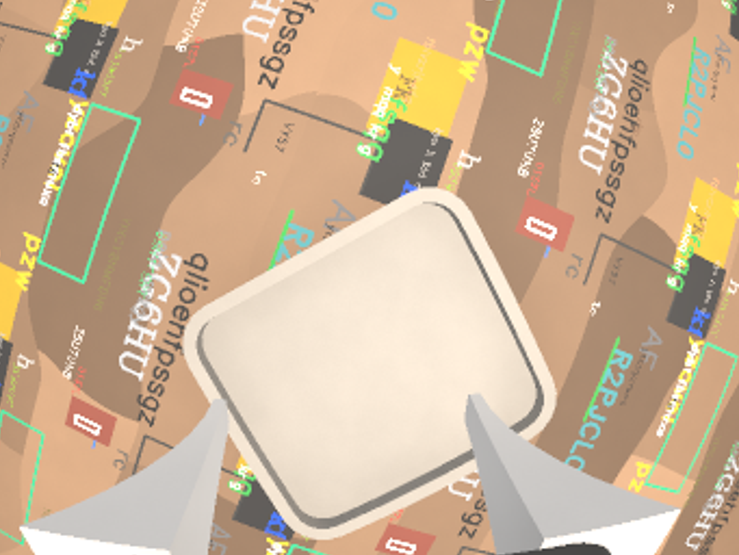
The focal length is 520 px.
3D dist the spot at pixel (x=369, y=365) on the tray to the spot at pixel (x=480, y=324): 6 cm
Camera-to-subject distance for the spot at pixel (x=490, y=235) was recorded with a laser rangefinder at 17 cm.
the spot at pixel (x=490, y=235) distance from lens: 17 cm
